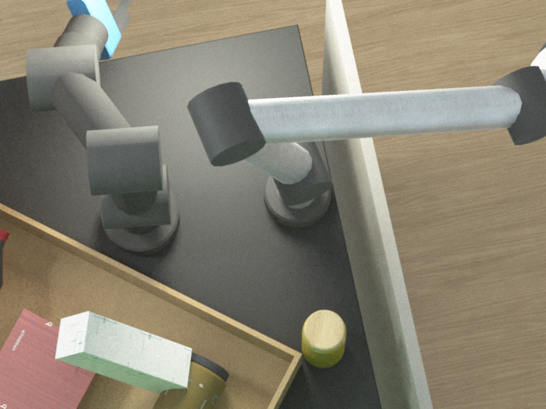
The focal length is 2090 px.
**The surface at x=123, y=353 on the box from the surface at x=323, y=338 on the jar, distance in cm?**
32

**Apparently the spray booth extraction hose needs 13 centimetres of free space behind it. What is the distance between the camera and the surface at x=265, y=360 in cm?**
344

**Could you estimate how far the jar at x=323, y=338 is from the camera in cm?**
331

